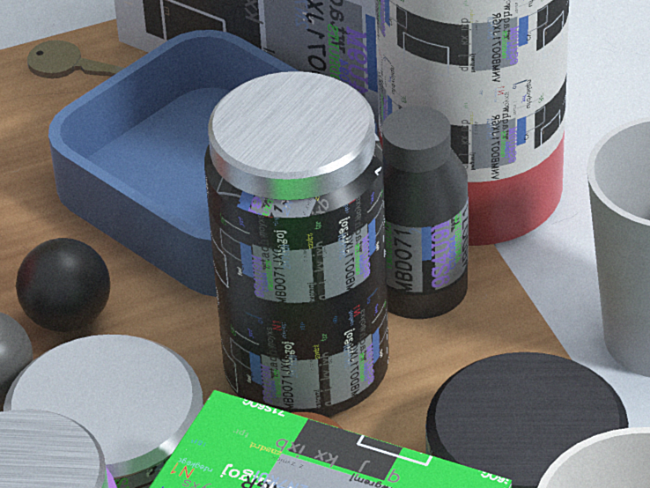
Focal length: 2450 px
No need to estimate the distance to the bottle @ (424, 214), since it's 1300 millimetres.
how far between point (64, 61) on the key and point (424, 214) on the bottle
328 millimetres
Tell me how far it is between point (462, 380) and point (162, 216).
208 millimetres
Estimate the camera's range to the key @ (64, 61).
1527 millimetres
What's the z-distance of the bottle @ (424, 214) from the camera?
1300 millimetres
